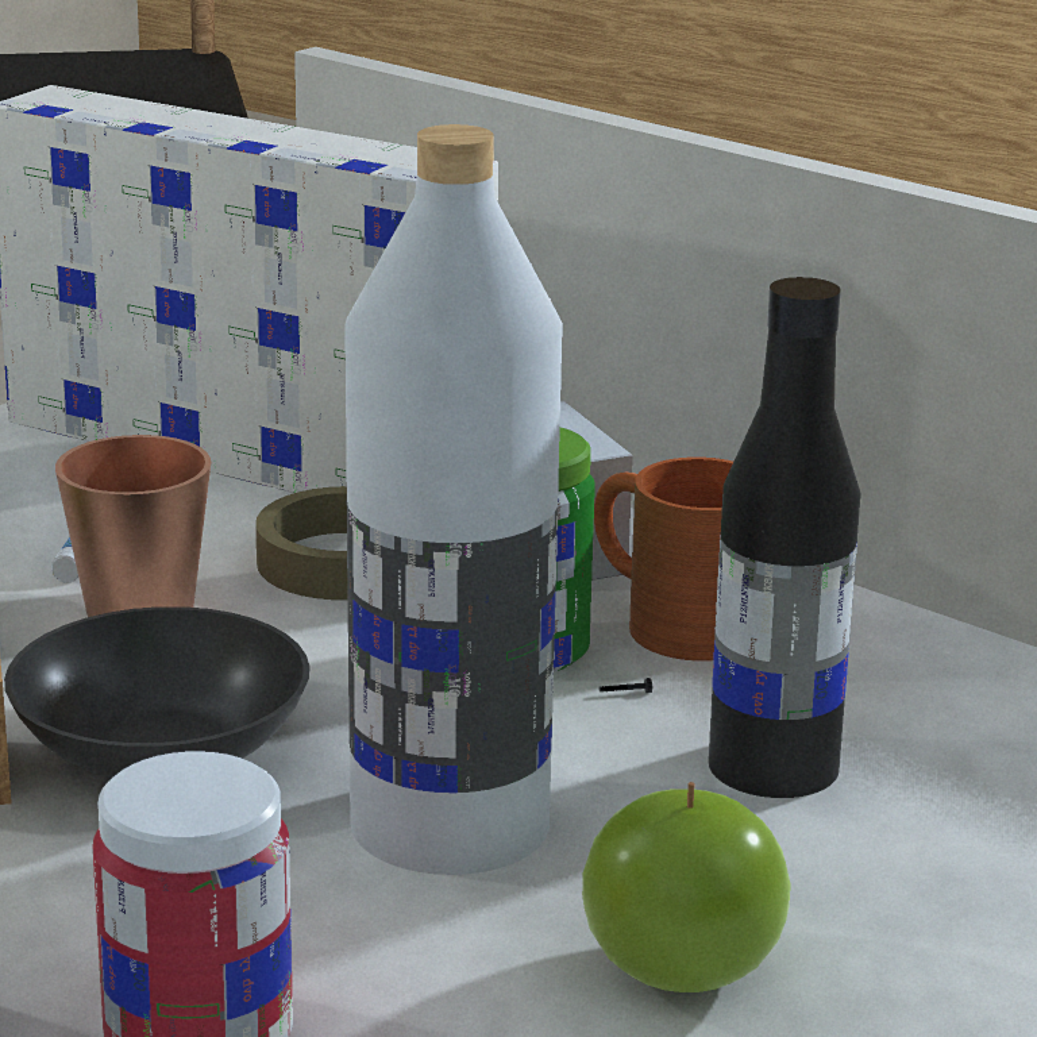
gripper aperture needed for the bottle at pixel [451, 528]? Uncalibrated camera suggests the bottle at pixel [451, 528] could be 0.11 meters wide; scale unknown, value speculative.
0.086 meters.
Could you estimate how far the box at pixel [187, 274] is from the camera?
1.445 meters.
